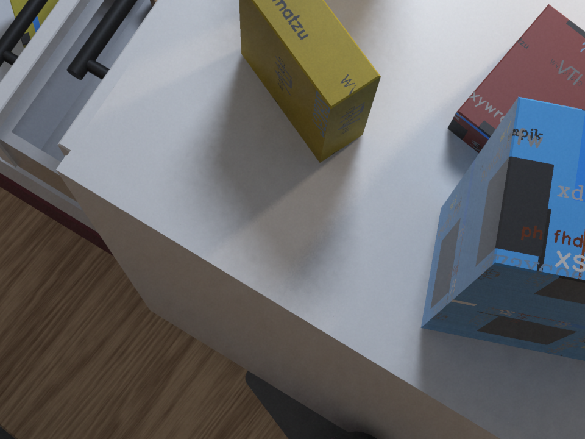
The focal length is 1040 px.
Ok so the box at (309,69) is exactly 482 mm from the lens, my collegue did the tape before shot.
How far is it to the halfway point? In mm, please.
241 mm
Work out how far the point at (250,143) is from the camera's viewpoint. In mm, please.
564 mm
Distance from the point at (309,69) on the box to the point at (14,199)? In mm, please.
656 mm
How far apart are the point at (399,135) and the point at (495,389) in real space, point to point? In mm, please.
143 mm
